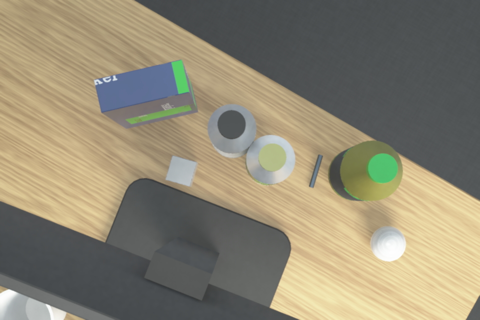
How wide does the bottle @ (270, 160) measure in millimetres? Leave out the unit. 56
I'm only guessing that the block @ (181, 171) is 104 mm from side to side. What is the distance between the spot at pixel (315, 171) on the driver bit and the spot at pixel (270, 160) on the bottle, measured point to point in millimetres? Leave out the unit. 150
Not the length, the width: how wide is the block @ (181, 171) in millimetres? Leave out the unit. 32
